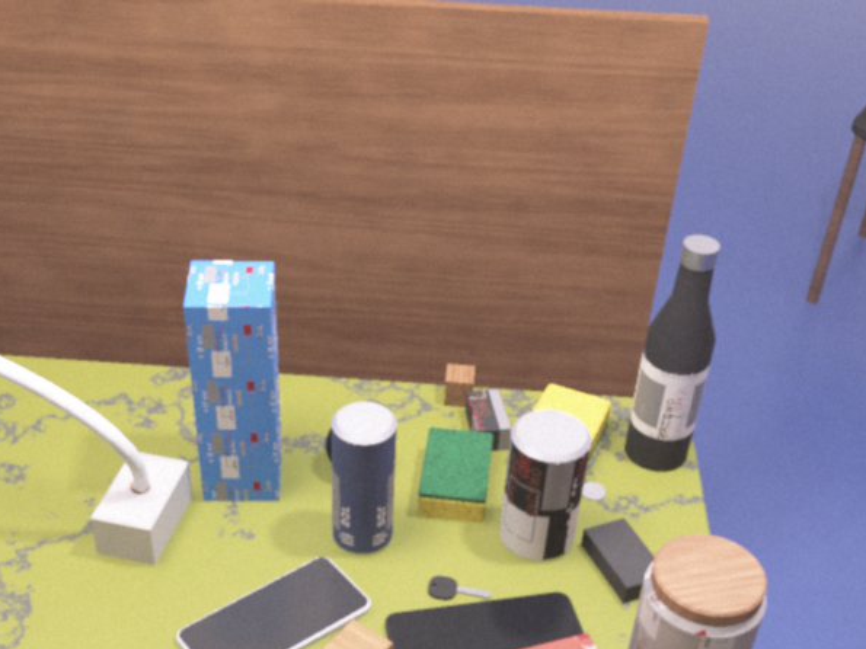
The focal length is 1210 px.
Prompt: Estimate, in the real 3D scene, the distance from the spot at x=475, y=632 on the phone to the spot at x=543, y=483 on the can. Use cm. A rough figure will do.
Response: Somewhere around 13 cm.

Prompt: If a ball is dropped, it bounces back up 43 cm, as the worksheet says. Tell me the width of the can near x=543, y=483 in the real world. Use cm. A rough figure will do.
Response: About 6 cm across.

